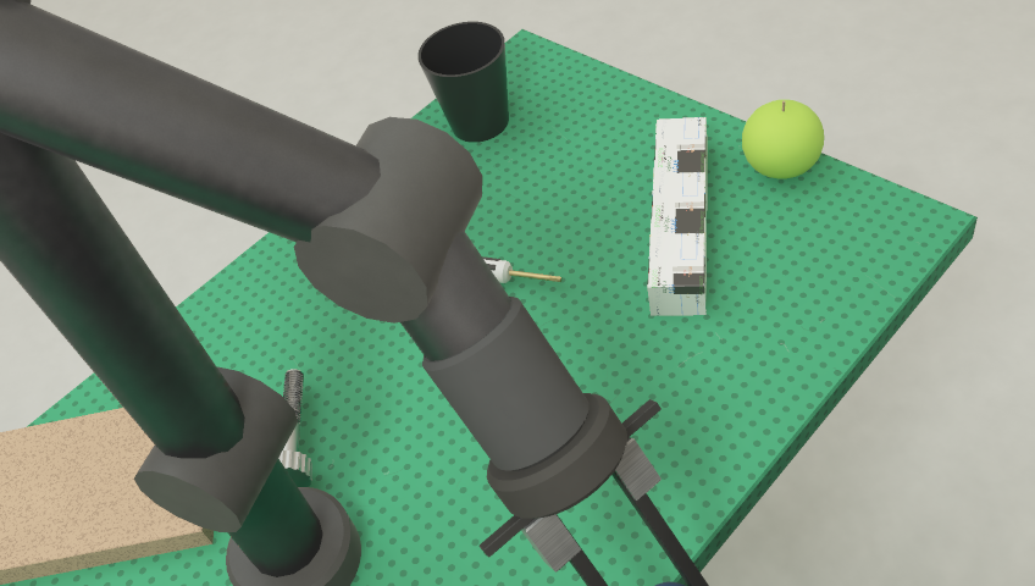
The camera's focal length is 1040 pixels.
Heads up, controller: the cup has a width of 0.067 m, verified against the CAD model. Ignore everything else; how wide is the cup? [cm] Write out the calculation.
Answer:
Actual size = 6.7 cm (from the question)
There's nothing to calculate: the width is 6.7 cm.
